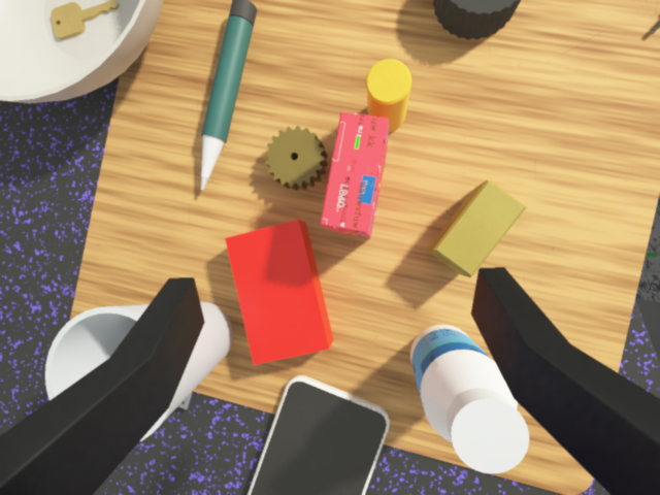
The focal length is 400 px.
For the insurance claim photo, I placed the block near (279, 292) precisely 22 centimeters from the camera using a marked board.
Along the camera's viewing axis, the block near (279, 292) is 22 centimeters out.
